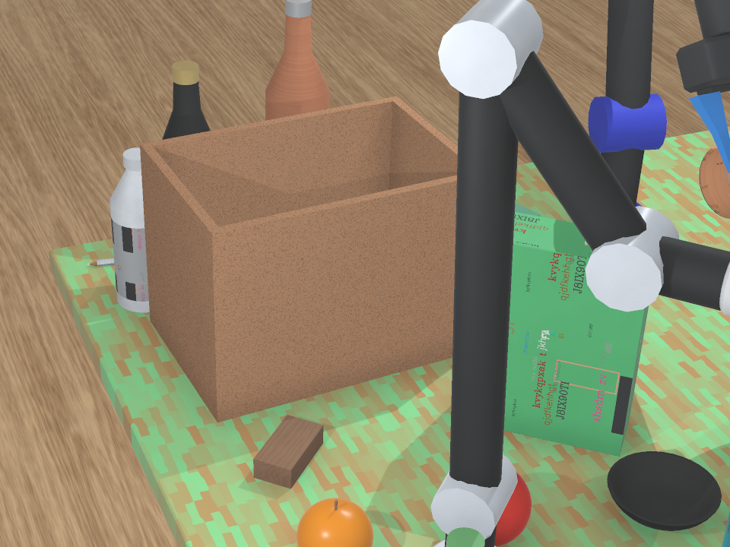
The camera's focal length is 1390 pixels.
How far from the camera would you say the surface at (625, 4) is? 1.59 meters.
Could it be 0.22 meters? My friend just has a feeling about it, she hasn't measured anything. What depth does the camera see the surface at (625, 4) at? 1.59 meters.
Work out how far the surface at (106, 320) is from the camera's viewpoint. 1.54 meters.
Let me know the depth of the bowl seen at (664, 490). 1.32 meters.
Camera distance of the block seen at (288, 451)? 1.32 meters.
